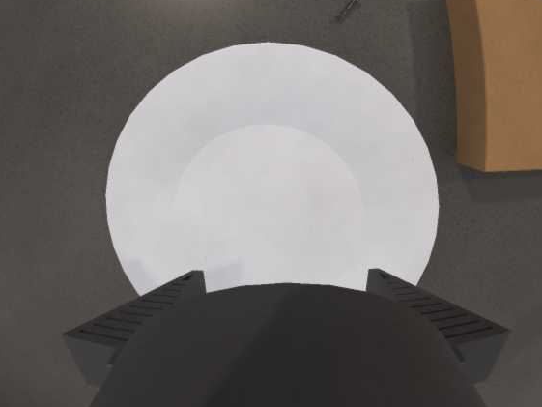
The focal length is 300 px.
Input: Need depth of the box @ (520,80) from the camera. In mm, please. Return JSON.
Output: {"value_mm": 127}
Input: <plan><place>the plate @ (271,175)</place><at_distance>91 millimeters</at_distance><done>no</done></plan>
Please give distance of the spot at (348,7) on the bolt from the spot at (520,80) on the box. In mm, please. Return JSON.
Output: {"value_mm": 118}
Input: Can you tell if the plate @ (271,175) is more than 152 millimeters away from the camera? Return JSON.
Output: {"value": true}
